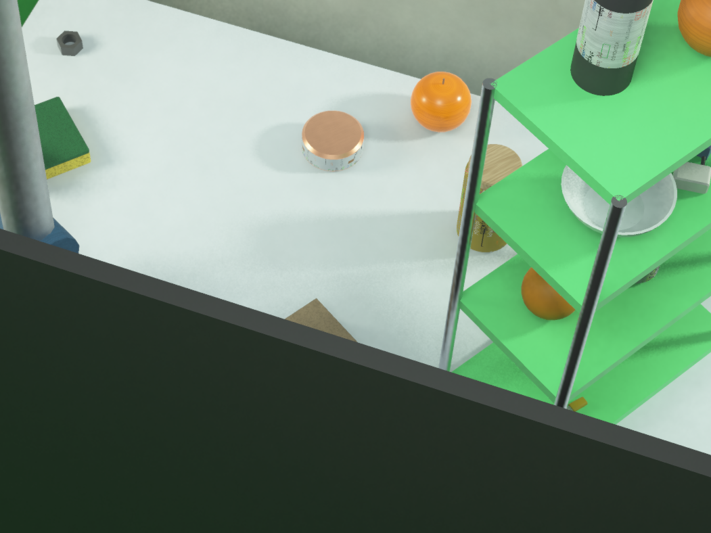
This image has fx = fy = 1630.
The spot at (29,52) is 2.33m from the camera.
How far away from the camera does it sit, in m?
2.33m
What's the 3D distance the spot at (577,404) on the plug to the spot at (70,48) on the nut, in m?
approx. 0.88m
